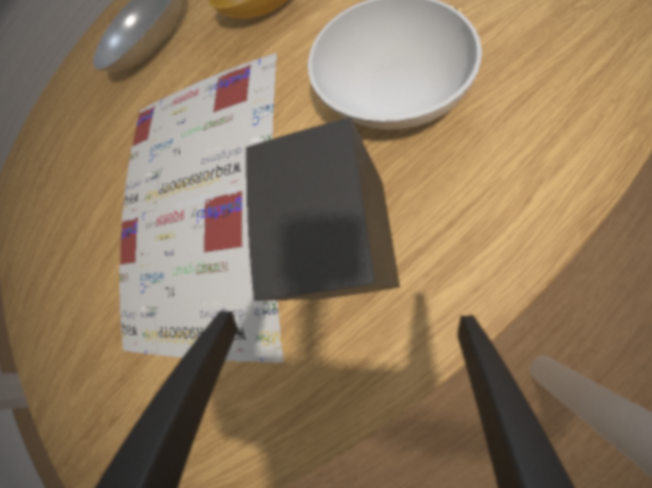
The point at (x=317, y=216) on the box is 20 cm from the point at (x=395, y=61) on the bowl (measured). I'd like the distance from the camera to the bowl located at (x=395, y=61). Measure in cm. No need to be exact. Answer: 26
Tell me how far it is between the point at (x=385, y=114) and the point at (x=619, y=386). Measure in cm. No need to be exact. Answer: 135
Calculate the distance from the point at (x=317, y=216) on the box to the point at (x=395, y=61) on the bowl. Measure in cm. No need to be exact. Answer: 20
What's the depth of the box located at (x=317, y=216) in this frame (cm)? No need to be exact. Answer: 15
